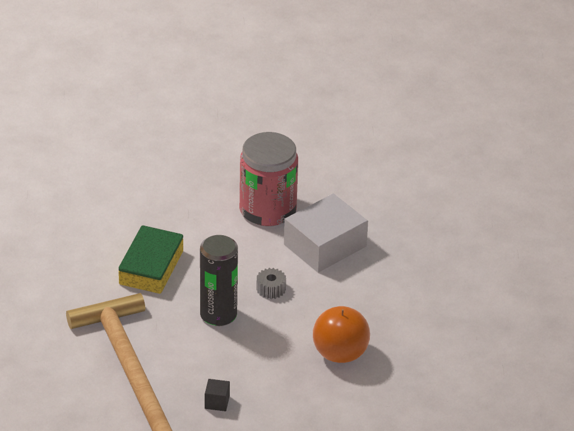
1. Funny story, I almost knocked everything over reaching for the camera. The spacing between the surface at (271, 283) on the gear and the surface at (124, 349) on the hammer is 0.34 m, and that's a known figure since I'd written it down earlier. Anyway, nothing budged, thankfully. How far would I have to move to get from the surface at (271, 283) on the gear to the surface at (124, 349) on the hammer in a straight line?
0.34 m
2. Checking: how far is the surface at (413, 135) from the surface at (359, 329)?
~0.71 m
